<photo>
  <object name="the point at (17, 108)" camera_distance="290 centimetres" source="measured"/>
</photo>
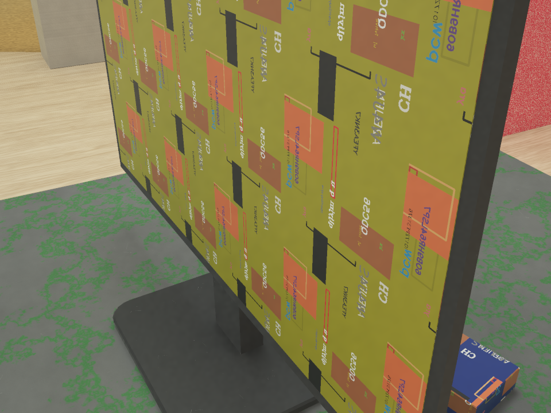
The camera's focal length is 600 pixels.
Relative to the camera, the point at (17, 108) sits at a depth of 290 centimetres.
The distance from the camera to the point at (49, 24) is 331 centimetres.
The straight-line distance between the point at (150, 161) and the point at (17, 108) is 255 centimetres.
